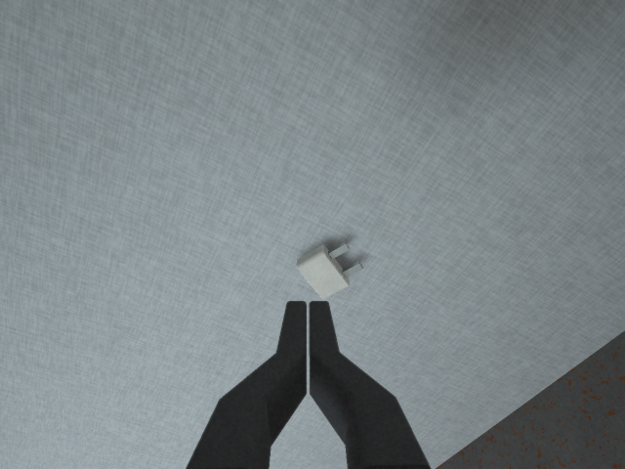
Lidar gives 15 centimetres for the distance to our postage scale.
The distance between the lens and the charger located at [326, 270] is 24 centimetres.
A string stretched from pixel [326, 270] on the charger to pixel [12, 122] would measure 25 centimetres.
